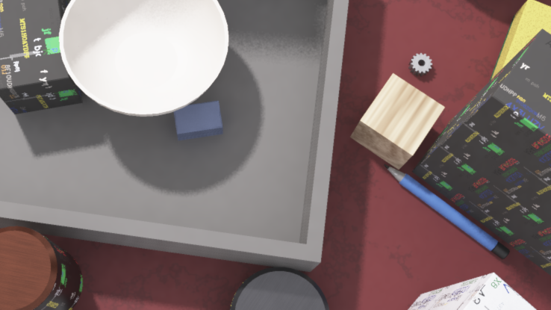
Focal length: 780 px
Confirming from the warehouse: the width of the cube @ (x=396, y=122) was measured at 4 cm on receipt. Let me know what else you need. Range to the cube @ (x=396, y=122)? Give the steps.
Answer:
Actual span = 4.0 cm (as stated)
Endpoints: (371, 104), (423, 139)
Apparent span = sqrt((423 - 371)**2 + (139 - 104)**2) = 63 px
Depth = focal length * actual span / apparent span = 780 * 4.0 / 63 = 49.5 cm
